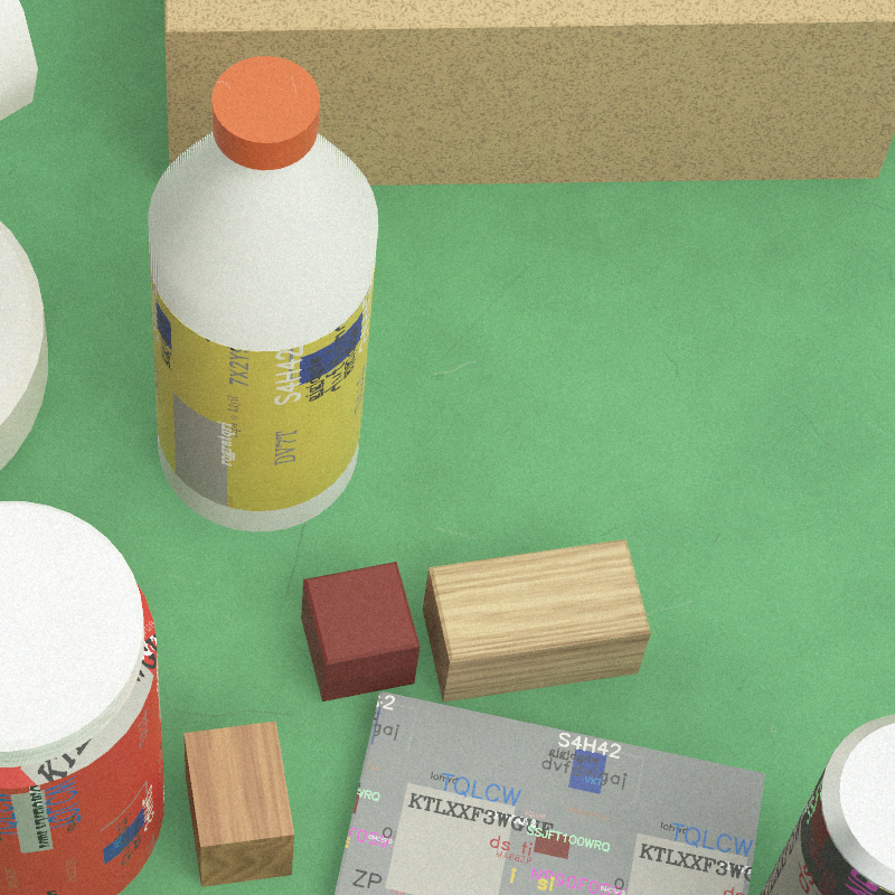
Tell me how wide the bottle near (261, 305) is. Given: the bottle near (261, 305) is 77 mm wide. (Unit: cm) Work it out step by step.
True size = 7.7 cm (from the question)
There's nothing to calculate: the width is 7.7 cm.
